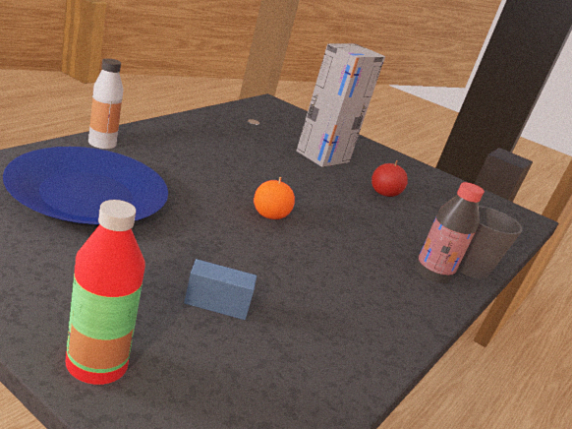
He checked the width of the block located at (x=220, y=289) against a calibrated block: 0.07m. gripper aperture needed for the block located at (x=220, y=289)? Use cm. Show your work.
Real span = 7.0 cm (from the question)
Answer: 7.0 cm
